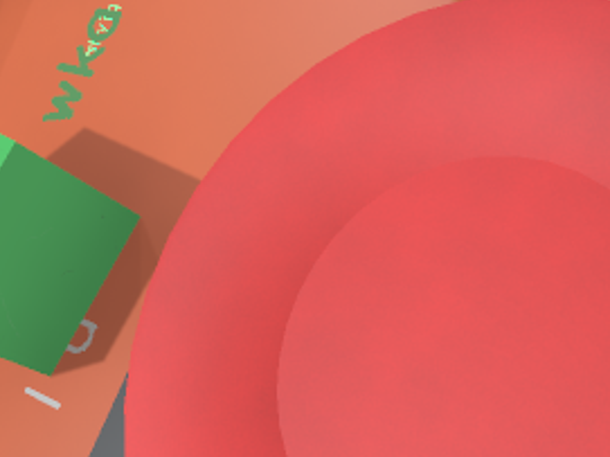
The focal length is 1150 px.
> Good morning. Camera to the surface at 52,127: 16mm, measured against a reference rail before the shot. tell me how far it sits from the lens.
That 16mm doesn't fit this picture. I'd estimate 383mm.
